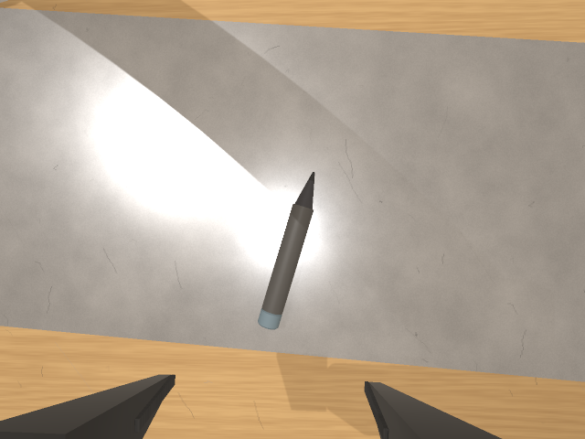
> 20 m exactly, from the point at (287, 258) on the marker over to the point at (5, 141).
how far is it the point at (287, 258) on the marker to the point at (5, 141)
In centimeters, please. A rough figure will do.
It looks closer to 20 centimetres, so I'd double-check that 20 m.
